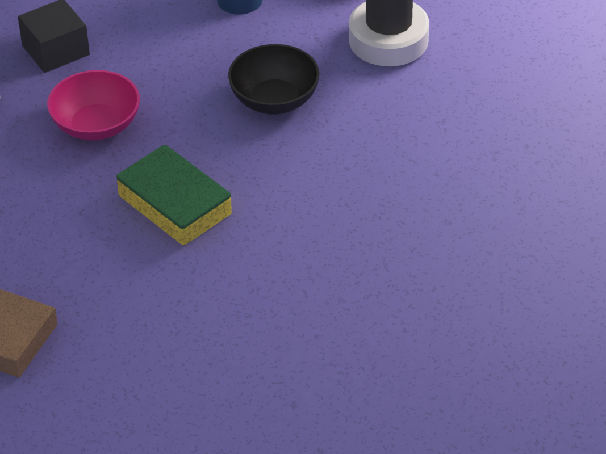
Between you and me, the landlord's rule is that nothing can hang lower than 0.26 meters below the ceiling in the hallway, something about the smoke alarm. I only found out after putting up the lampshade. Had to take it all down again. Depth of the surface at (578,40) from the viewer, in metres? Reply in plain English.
About 2.46 meters.
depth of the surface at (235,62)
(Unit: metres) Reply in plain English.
Around 2.39 meters.
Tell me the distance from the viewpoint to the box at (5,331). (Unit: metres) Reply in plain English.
Looks like 2.12 meters.
